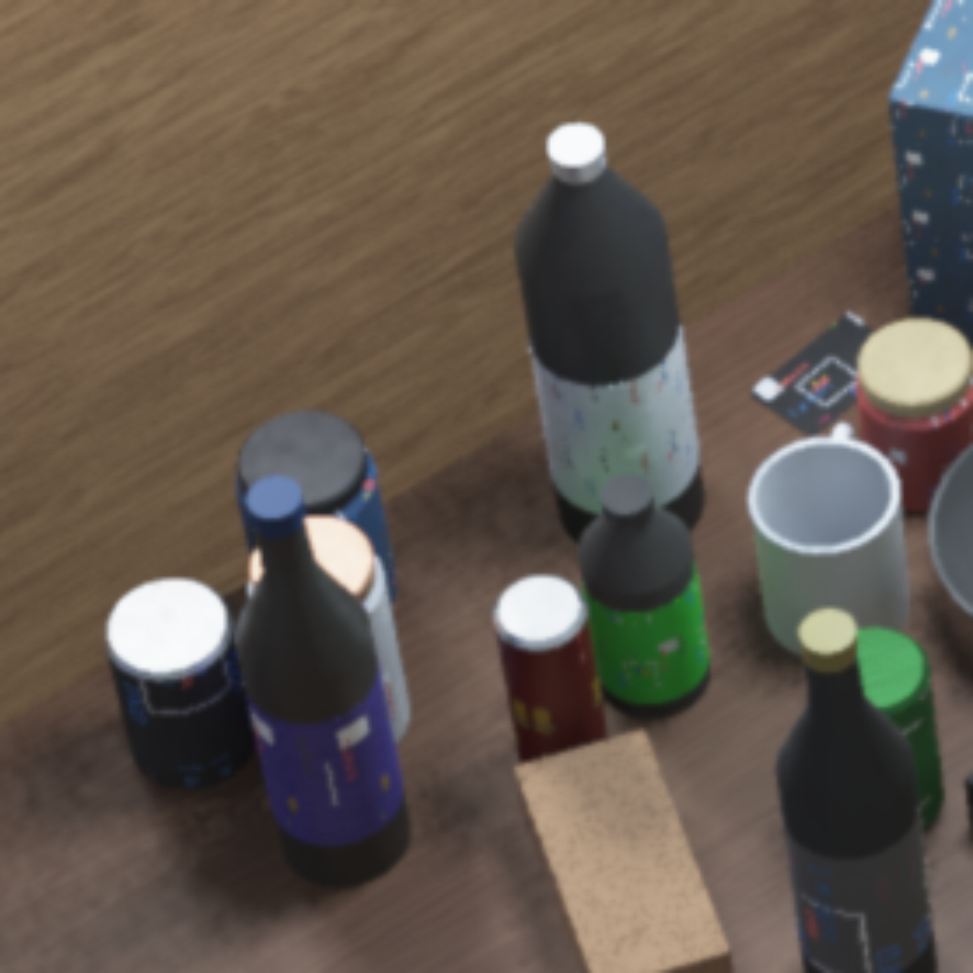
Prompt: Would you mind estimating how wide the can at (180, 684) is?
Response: about 7 cm

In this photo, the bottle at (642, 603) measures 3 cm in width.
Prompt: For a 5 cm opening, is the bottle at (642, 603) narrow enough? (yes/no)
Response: yes

